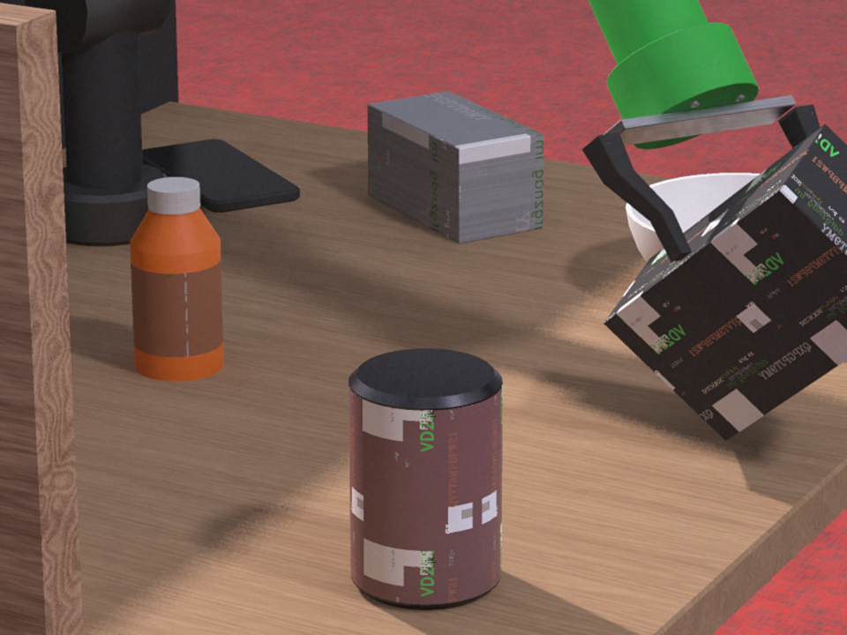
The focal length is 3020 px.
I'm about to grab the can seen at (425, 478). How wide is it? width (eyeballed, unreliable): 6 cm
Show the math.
Distance from the camera ≈ 144.8 cm
Edge pixels: (349, 479), (501, 479)
Size in pixels = 501 - 349 = 152 px
Actual size = distance from the camera * size in pixels / focal length = 144.8 * 152 / 3020 = 7.3 cm
